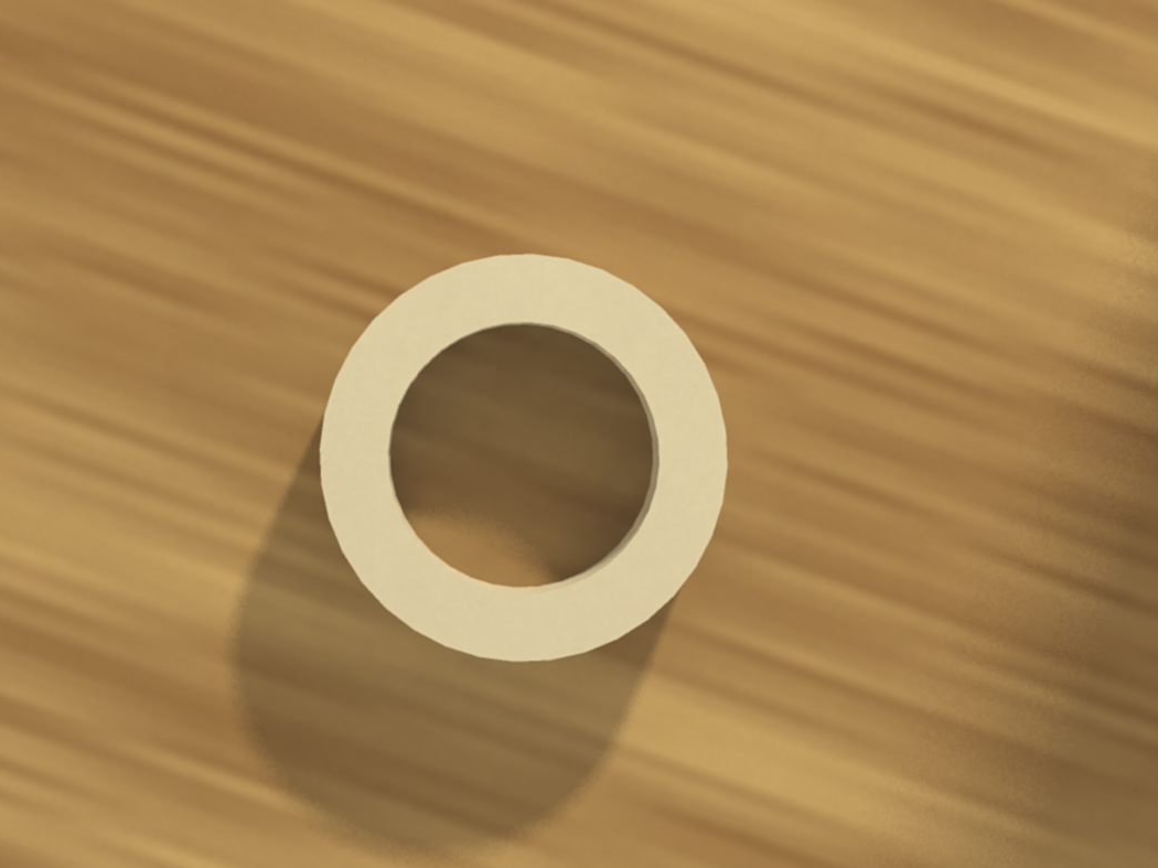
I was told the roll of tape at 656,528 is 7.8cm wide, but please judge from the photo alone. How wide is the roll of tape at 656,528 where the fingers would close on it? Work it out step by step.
Distance from the camera ≈ 58.8 cm
Opposite edges: (326, 500), (721, 414)
Span in the image = √((721 - 326)² + (500 - 414)²) = 404 px
Focal length ≈ 5000 px
Actual span = distance from the camera × span in the image / focal length = 58.8 × 404 / 5000 = 4.8 cm
